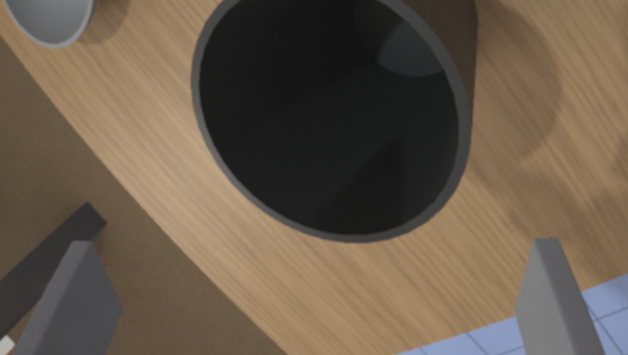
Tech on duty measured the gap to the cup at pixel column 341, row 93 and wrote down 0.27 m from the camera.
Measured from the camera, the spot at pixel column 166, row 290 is 2.74 m away.
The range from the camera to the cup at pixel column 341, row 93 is 0.27 m.
